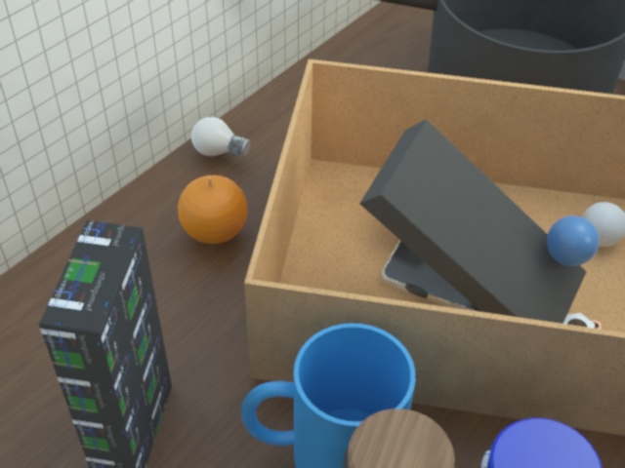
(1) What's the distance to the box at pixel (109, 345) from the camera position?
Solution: roughly 55 cm
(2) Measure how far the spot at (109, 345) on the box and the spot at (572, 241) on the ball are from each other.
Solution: roughly 36 cm
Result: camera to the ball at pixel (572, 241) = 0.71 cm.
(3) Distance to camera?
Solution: About 70 cm, going by the photo. Is 0.71 cm a typo?
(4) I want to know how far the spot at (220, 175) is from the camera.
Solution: roughly 88 cm
